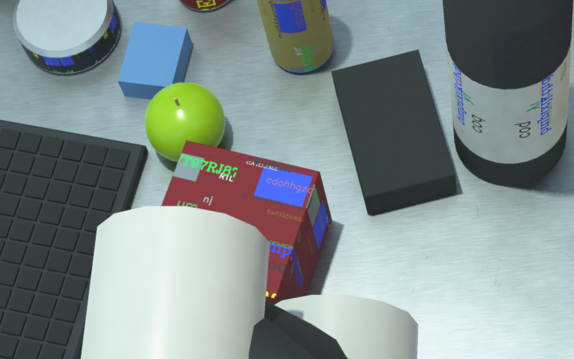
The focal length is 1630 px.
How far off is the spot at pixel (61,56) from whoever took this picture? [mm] 1336
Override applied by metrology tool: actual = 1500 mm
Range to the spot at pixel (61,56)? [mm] 1500
